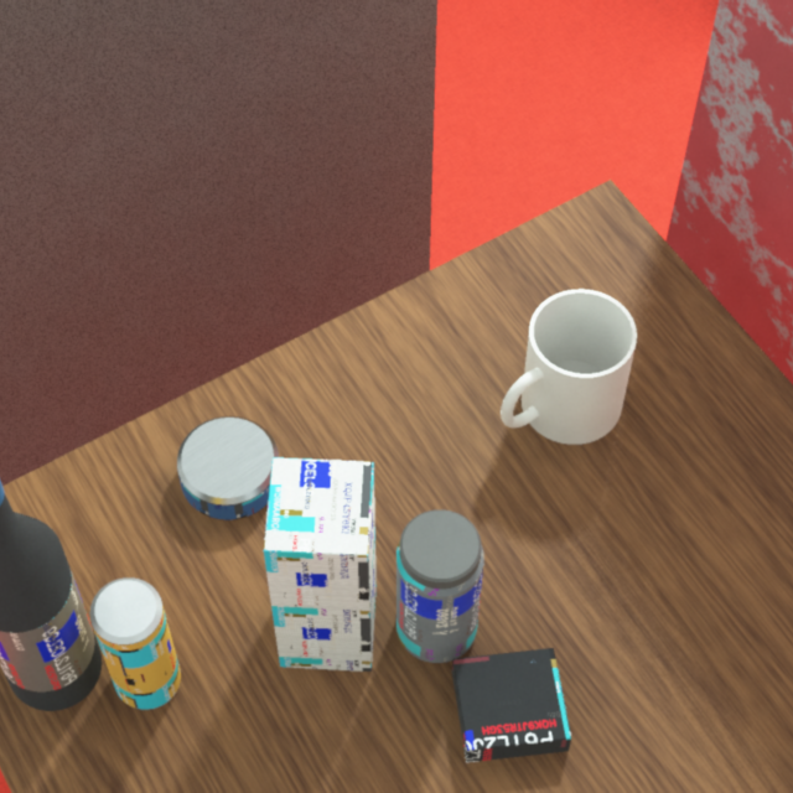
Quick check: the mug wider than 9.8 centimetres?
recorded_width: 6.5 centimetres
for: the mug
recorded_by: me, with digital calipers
no
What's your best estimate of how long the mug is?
9.6 centimetres
